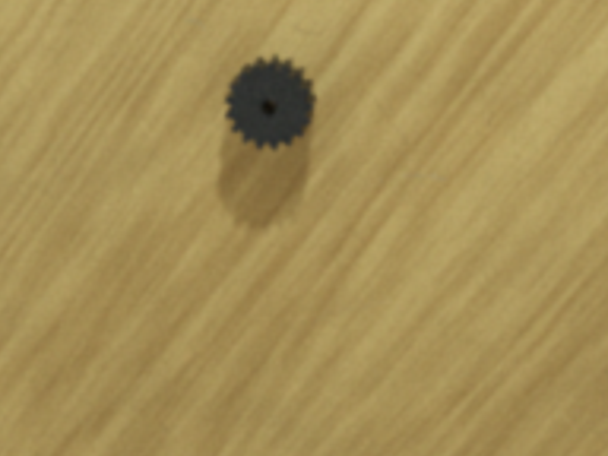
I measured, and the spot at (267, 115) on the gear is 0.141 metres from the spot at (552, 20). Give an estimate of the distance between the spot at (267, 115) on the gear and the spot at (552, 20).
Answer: 0.141 metres.
